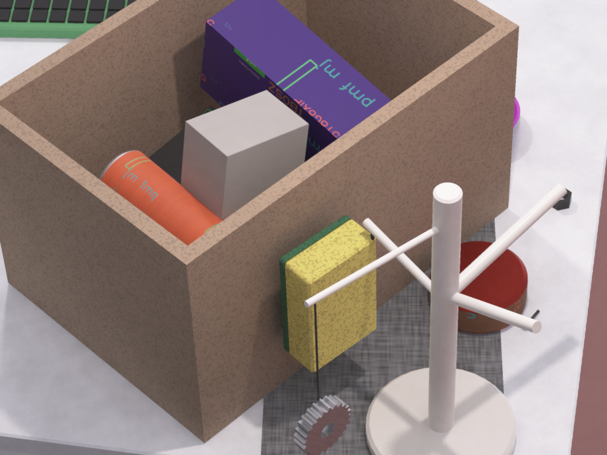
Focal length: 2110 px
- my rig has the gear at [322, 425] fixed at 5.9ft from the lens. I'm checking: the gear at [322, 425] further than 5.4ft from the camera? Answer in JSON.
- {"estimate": true}
